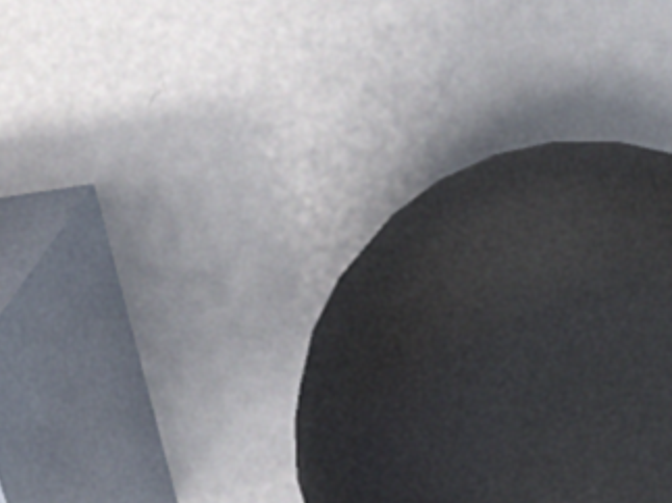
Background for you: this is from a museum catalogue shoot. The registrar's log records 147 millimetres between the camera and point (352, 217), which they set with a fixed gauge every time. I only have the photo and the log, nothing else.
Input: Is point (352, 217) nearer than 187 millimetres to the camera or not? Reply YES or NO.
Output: YES
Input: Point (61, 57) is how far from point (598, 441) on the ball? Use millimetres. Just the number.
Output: 82
